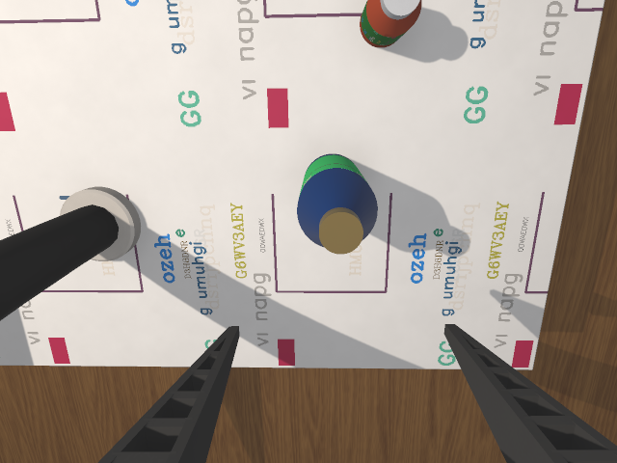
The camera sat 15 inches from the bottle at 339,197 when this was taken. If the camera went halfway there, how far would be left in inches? 7.5 inches.
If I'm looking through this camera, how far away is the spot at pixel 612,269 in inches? About 62.3 inches.
